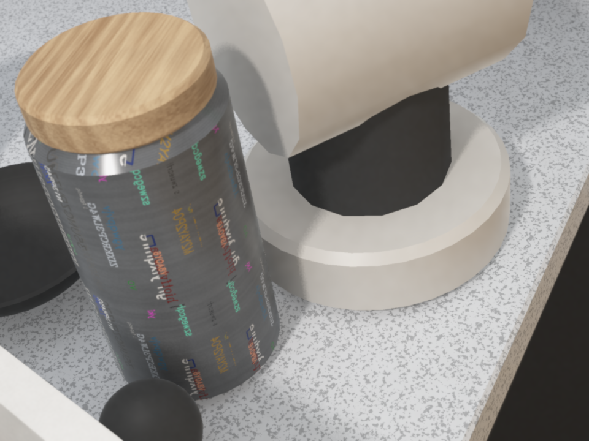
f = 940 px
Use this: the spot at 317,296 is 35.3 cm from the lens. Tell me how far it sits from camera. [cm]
35.3 cm.
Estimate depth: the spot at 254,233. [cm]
~31 cm.
